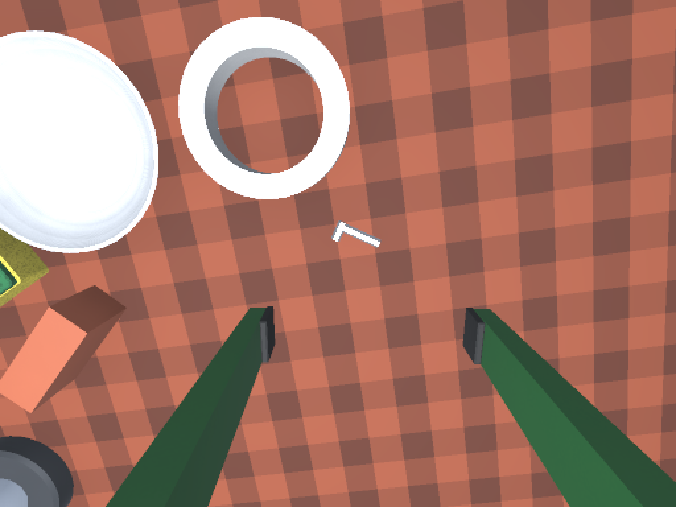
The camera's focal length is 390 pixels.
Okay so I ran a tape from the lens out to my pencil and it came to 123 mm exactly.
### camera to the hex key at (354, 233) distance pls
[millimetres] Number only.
277

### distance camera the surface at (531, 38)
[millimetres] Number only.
250

